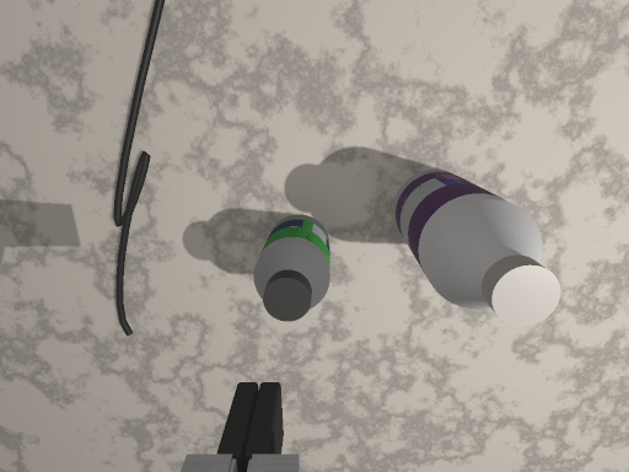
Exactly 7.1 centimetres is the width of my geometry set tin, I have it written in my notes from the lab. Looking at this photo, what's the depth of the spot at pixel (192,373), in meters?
It's about 0.403 meters away.
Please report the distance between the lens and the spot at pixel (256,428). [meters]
Around 0.126 meters.
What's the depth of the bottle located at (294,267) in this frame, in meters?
It's 0.264 meters away.
